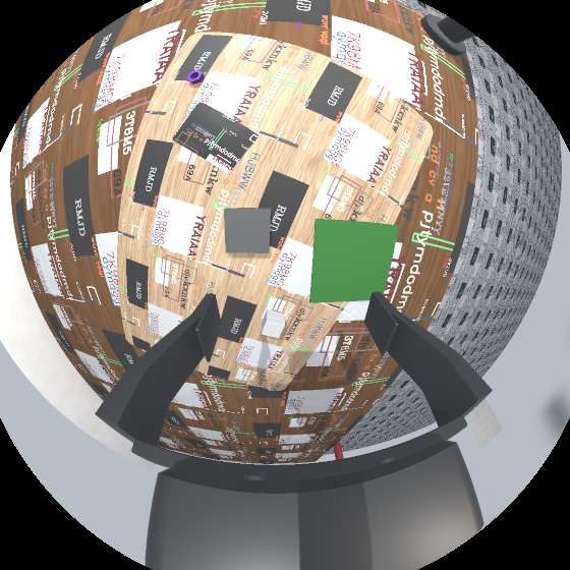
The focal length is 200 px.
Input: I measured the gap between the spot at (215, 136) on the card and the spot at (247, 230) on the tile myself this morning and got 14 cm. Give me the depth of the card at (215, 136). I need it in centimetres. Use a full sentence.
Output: Measured from the camera, the card at (215, 136) is 19.3 cm away.
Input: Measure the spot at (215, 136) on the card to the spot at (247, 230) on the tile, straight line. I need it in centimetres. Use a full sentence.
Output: A string stretched from the spot at (215, 136) on the card to the spot at (247, 230) on the tile would measure 14 cm.
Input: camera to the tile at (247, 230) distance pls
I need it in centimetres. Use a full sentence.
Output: Seen from the camera, the tile at (247, 230) lies at a depth of 24.9 cm.
